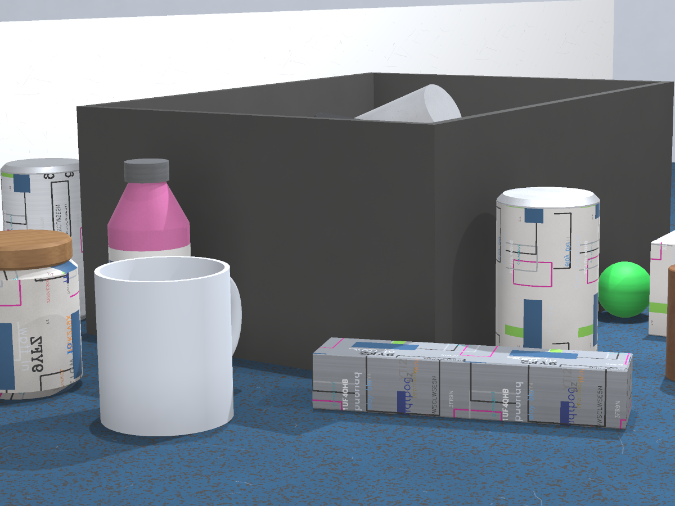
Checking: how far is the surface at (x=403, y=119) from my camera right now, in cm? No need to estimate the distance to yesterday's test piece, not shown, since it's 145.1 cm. 123.2 cm
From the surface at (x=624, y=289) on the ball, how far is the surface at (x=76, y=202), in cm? 42.1 cm
